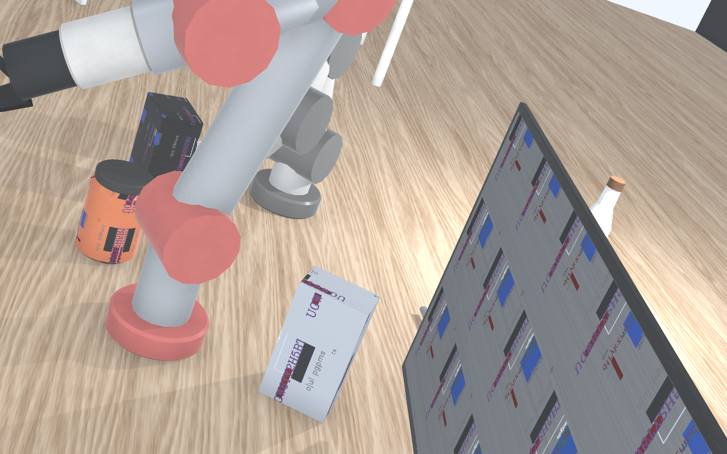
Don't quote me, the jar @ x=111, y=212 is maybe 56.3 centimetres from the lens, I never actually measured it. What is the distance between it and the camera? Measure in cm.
128.5

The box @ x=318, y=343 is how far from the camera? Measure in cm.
114.4

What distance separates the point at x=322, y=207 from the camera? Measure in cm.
174.7

